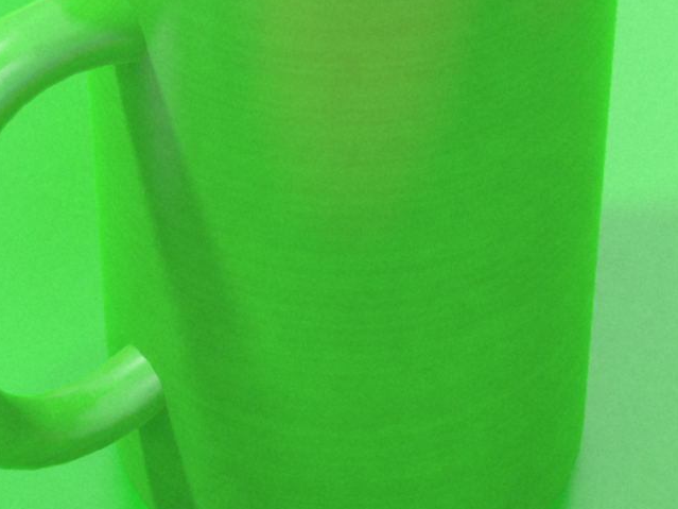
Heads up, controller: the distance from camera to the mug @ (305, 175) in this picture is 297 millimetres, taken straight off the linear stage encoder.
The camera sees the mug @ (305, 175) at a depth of 297 millimetres.
